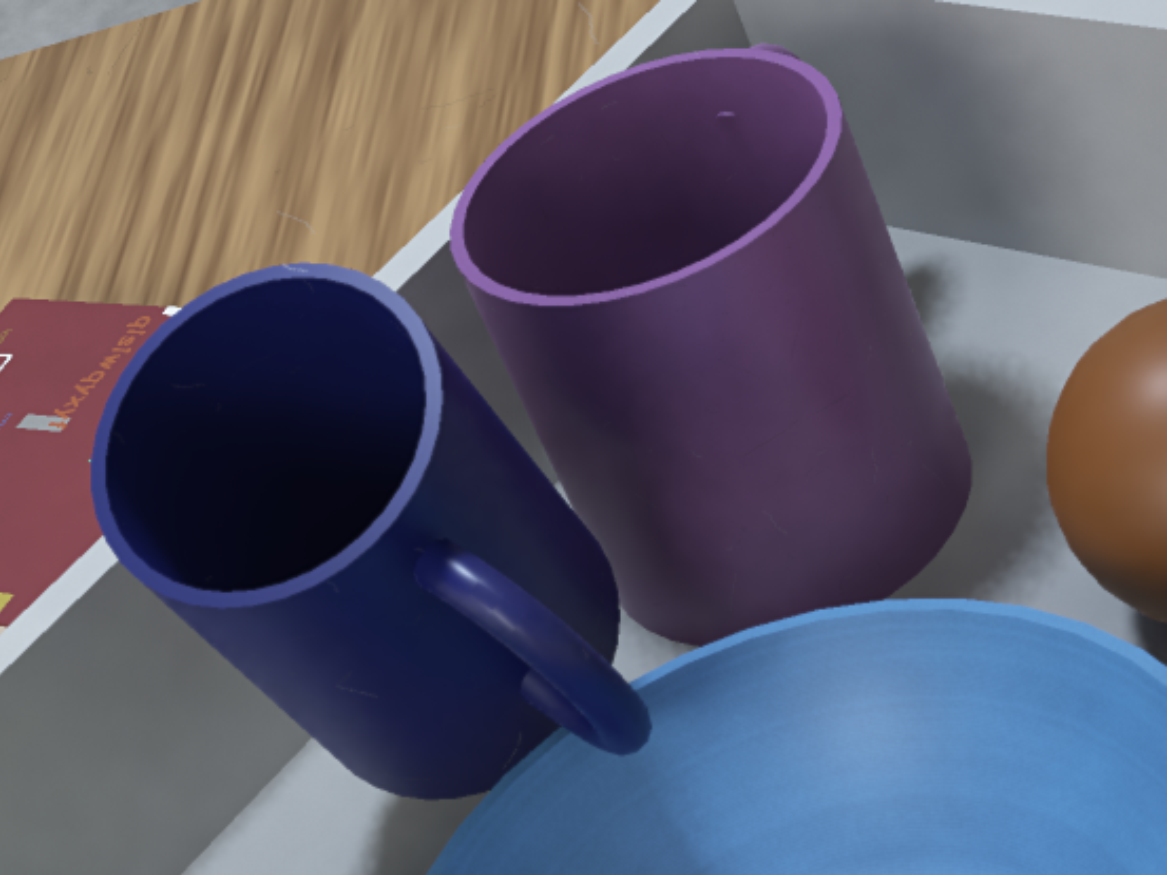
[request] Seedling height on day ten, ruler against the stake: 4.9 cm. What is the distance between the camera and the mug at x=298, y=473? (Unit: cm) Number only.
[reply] 63.5
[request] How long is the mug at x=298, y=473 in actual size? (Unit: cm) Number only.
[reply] 11.2
